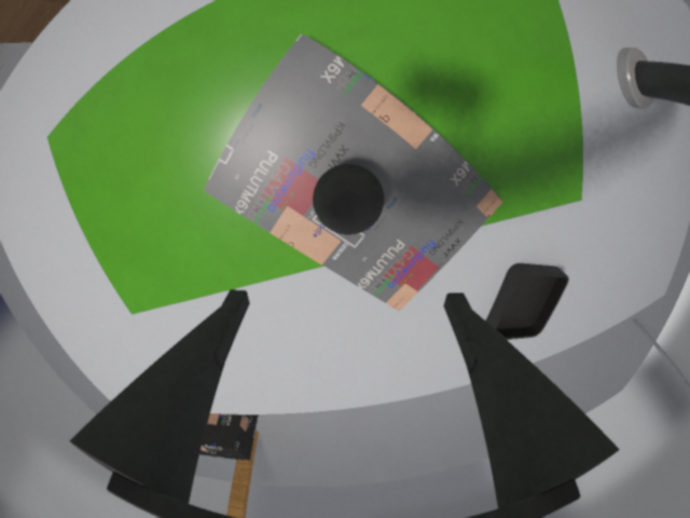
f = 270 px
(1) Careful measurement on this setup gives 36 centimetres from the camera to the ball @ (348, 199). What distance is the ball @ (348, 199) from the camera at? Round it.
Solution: 36 centimetres
